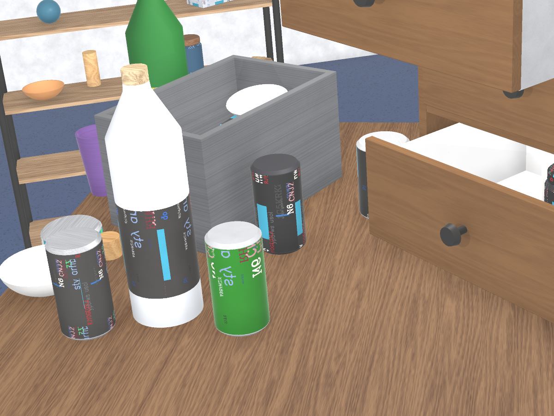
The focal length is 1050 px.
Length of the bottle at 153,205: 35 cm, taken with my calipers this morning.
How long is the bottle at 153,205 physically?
35 cm
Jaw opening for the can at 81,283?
About 7.2 cm
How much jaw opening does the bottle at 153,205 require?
About 9.5 cm
